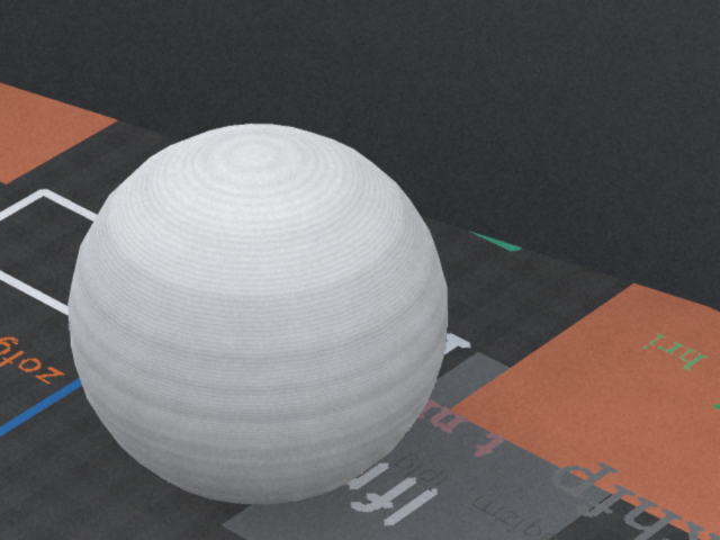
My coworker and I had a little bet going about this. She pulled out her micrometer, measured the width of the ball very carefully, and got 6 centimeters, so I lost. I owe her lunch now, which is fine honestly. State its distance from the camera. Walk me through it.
Real size = 6.0 cm (from the question)
Edge pixels: (69, 313), (446, 313)
Apparent size = 446 - 69 = 377 px
Focal length ≈ 3870 px
Depth = focal length · real size / apparent size = 3870 · 6.0 / 377 = 61.6 cm
